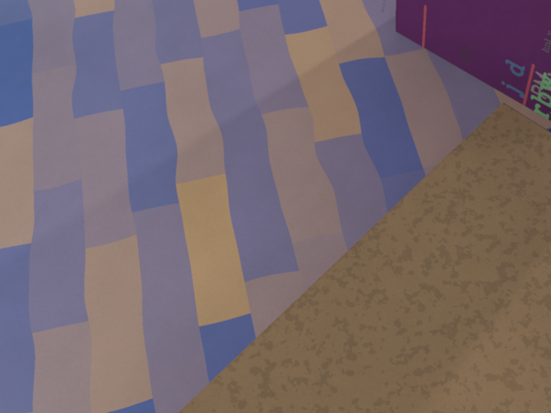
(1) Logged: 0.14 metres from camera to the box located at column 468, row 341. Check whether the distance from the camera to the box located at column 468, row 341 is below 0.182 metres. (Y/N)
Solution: Y.
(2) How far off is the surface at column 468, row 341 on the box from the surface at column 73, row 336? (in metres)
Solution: 0.086 metres.
